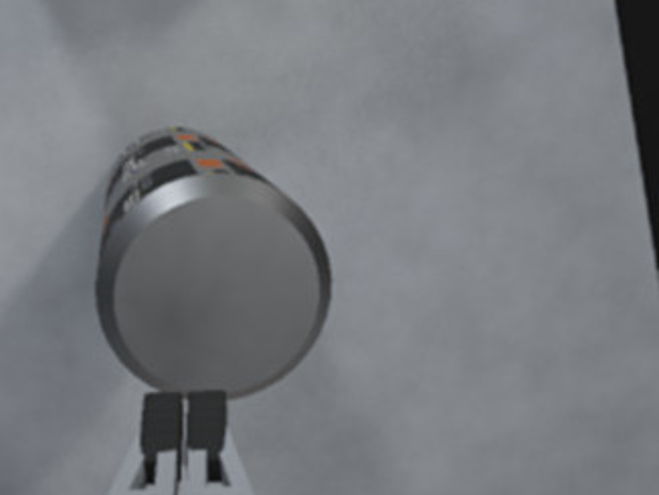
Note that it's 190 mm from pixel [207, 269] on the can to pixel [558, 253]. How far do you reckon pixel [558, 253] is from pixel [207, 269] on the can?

190 mm

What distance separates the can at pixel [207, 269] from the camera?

Approximately 137 mm

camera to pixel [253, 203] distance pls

Approximately 137 mm

